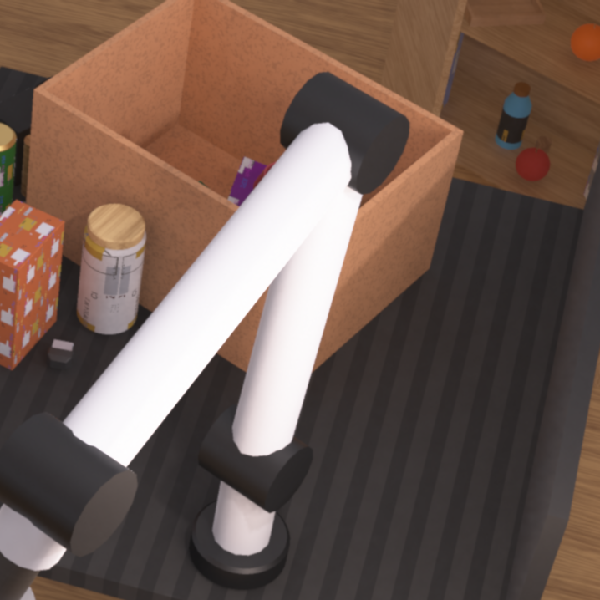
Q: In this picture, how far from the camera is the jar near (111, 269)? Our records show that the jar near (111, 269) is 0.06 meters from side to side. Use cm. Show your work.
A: True span = 6.0 cm (as stated)
Edges: (81, 266), (141, 271)
Apparent span = √((141 - 81)² + (271 - 266)²) = 60 px
Focal length ≈ 2190 px
Distance from the camera = focal length · true span / apparent span = 2190 · 6.0 / 60 = 219.0 cm
